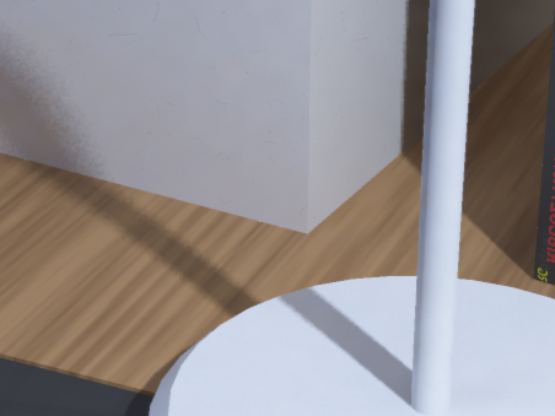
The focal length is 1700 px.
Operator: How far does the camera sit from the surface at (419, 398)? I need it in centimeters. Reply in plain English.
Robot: The surface at (419, 398) sits 39 cm from the camera.
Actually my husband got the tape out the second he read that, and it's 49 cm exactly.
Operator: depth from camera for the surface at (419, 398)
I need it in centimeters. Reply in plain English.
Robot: The camera sees the surface at (419, 398) at a depth of 49 cm.
